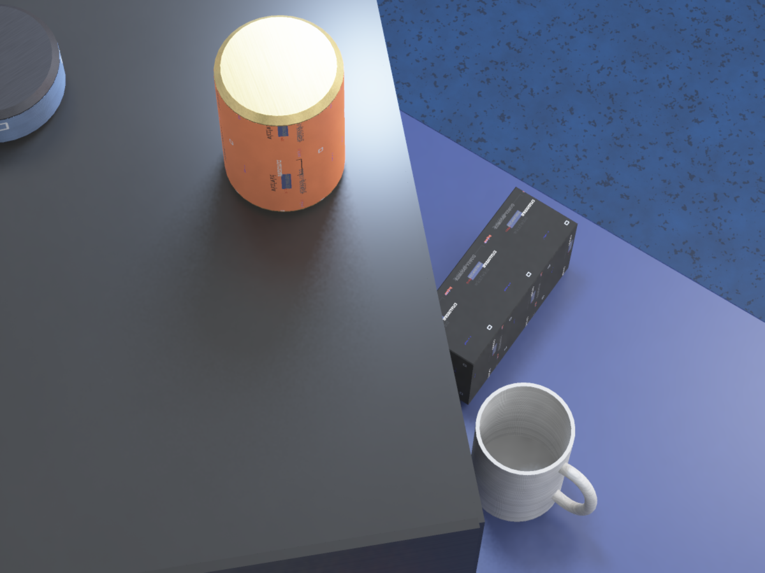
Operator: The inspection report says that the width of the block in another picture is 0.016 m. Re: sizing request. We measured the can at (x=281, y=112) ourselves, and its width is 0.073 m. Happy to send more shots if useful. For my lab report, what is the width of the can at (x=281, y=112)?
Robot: I'll go with the given 0.073 m.
